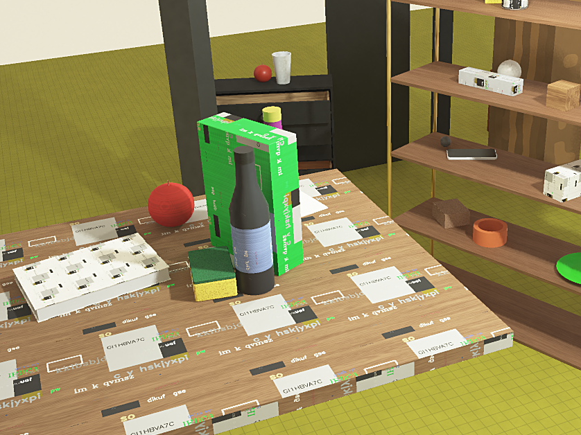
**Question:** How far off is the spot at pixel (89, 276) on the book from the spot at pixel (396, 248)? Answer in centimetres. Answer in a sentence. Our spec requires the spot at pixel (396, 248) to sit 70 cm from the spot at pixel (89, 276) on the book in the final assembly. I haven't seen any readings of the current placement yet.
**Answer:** Going straight from the spot at pixel (89, 276) on the book to the spot at pixel (396, 248) covers 50.2 cm.

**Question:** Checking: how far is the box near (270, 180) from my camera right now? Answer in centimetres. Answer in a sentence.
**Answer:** The box near (270, 180) has a depth from the camera of 121.8 cm.

